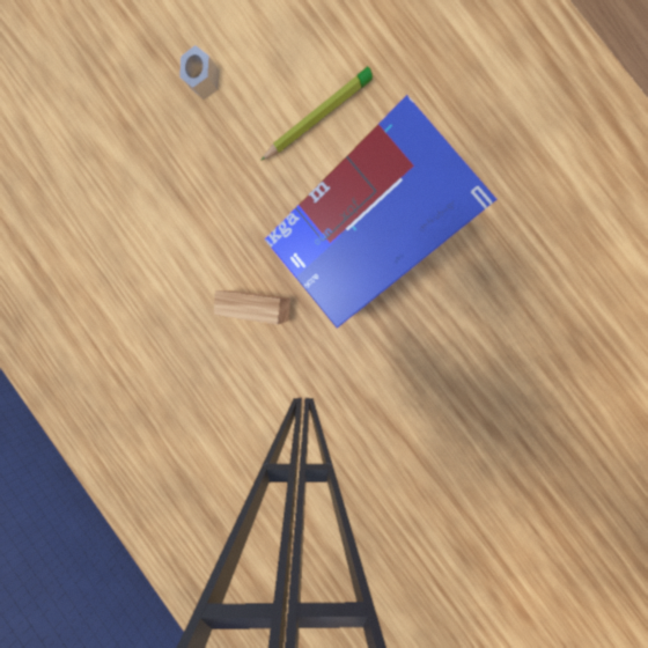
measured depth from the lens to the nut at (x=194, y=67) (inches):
8.1
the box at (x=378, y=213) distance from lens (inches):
4.8
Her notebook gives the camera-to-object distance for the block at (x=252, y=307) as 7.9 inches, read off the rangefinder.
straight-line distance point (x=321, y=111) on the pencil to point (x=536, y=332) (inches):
9.1
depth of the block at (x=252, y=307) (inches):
7.9
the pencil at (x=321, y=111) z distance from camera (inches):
7.4
